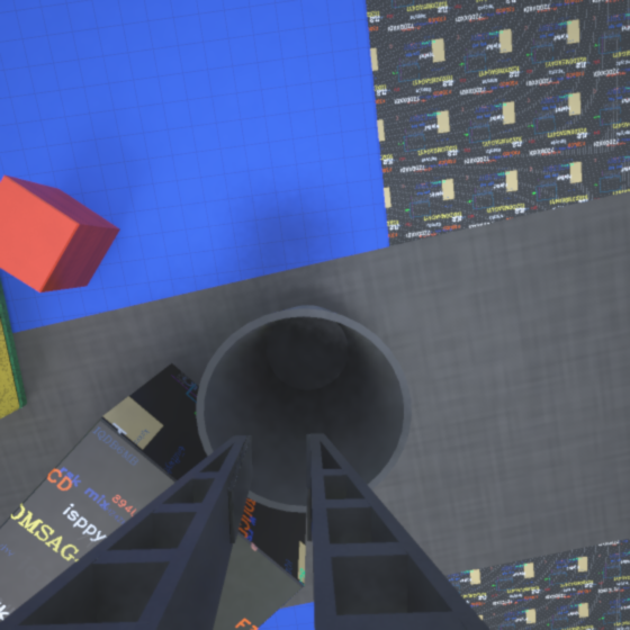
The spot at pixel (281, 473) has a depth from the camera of 6.8 inches.
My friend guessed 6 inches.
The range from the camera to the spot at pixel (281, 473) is 6.8 inches.
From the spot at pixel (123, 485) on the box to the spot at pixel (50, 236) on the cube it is 5.2 inches.
